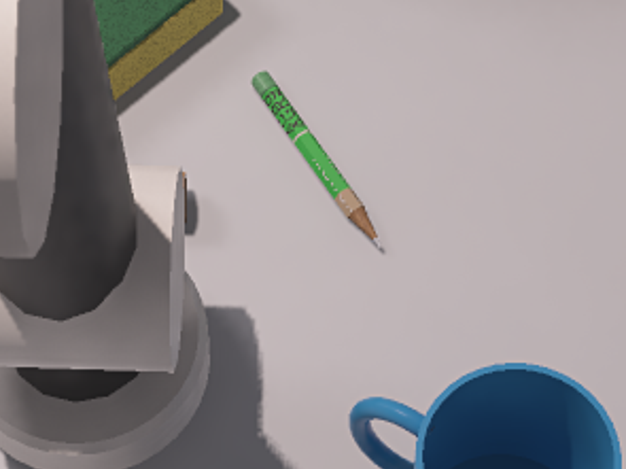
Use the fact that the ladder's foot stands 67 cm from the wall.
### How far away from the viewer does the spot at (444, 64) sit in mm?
1288 millimeters

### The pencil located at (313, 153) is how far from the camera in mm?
1254 millimeters

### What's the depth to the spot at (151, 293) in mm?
1074 millimeters

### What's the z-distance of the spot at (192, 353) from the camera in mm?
1178 millimeters

